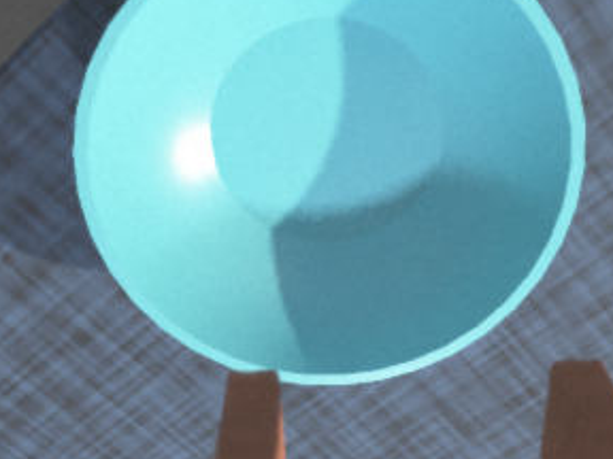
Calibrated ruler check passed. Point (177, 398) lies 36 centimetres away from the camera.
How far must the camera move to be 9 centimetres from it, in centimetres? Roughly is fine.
27
